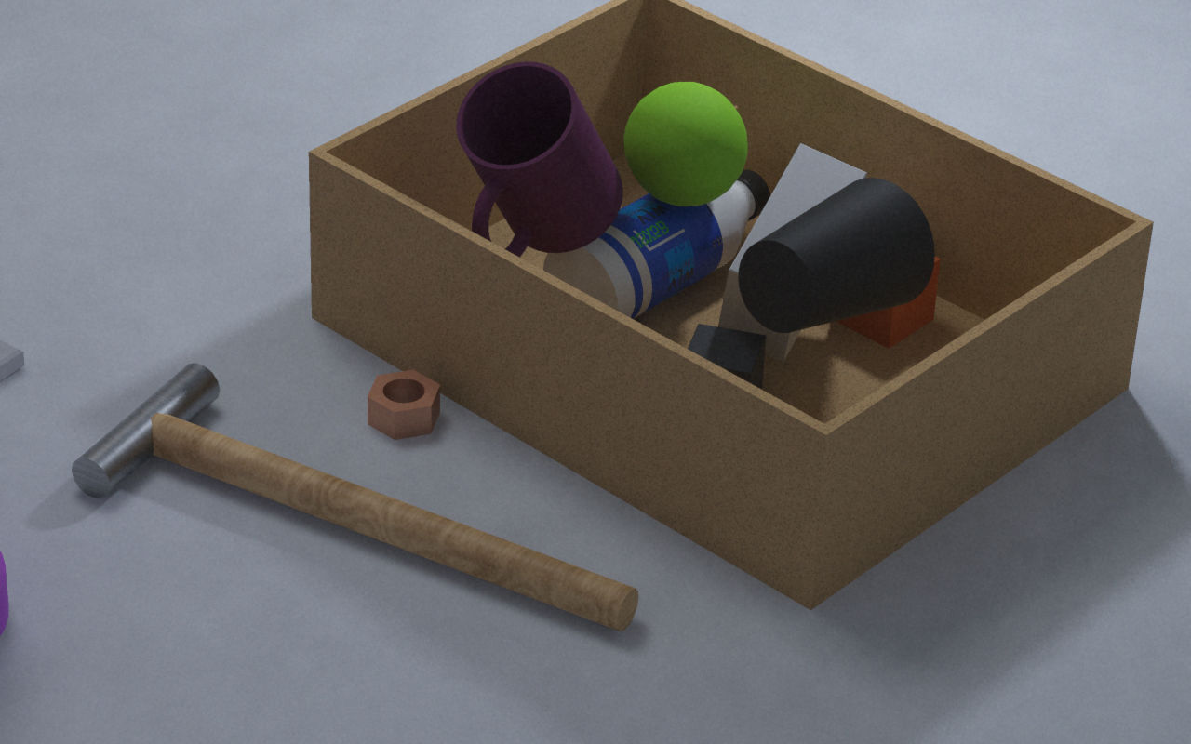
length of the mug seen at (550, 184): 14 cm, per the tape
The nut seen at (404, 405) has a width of 5 cm.
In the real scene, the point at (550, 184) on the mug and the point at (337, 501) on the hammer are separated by 27 cm, point to point.
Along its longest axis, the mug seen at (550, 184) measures 14 cm.
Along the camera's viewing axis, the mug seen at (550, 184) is 233 cm out.
